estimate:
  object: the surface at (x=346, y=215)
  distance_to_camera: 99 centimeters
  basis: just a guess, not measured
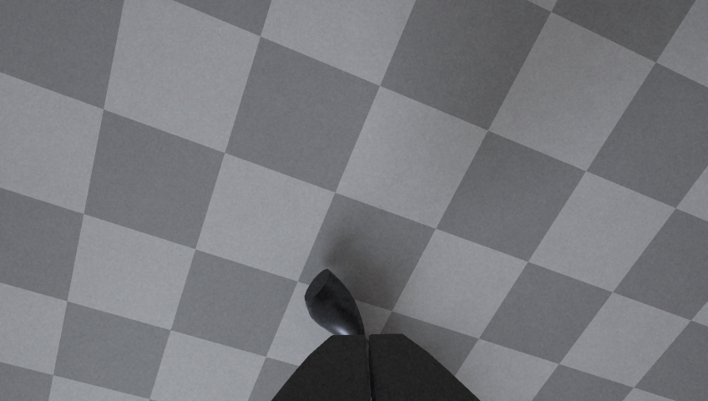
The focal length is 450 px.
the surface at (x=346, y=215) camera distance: 11.5 centimeters.
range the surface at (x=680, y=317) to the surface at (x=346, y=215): 10.5 centimeters.
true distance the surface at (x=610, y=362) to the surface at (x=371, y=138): 10.5 centimeters.
